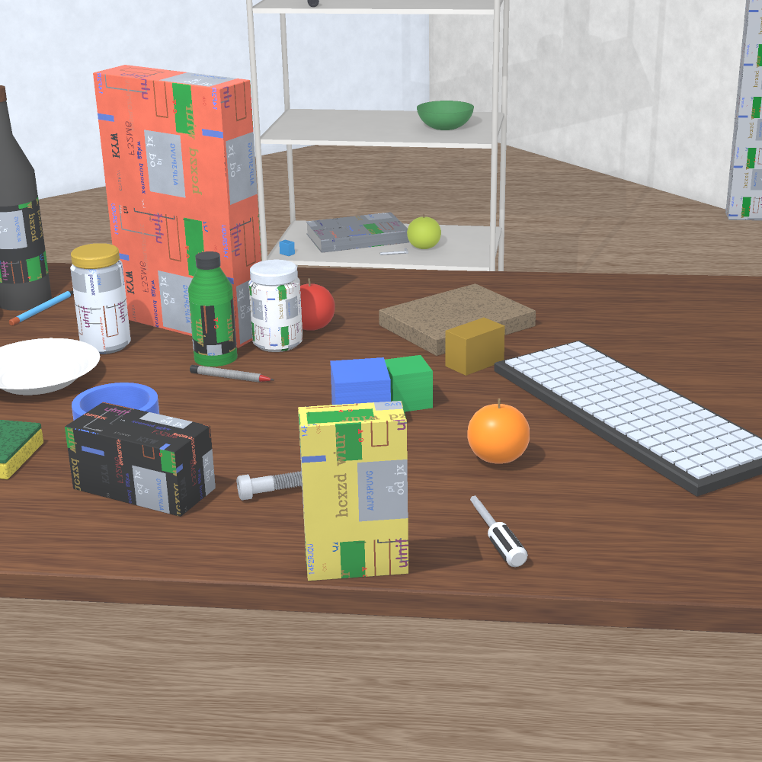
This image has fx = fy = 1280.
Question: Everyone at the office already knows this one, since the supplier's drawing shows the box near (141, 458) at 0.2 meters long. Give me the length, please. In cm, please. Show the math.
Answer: True size: about 20.0 cm (as stated)
There's nothing to calculate: the length is 20.0 cm.
